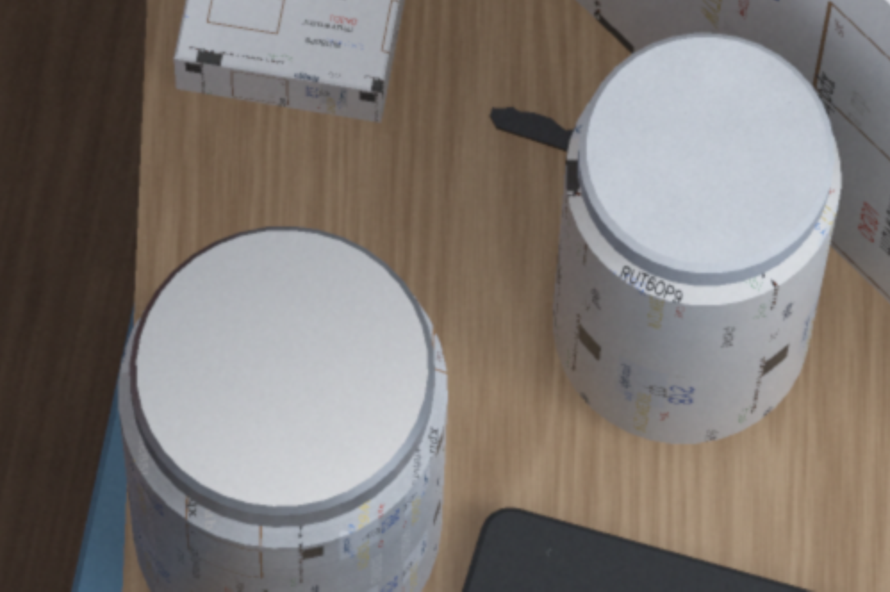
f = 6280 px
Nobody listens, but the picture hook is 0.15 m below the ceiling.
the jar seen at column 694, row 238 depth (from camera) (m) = 1.7
